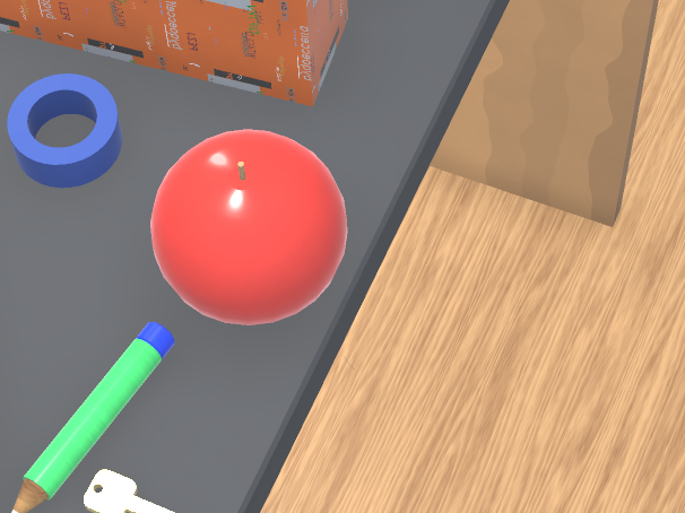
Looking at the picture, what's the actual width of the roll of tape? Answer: 4.9 centimetres
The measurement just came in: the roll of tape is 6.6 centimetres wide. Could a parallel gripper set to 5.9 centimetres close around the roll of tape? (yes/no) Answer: No
